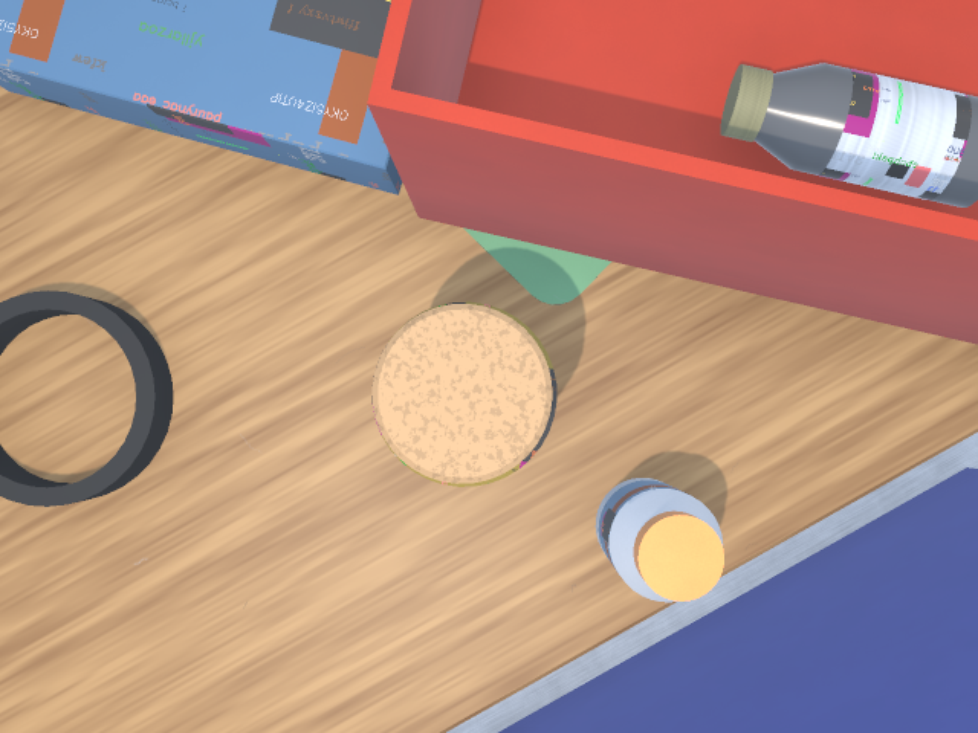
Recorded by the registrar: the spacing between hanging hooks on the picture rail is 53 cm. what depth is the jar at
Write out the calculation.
True span ≈ 5.6 cm
Edges: (373, 394), (555, 394)
Span in the image = 555 − 373 = 182 px
Focal length ≈ 1000 px
Depth = focal length × true span / span in the image = 1000 × 5.6 / 182 = 30.8 cm
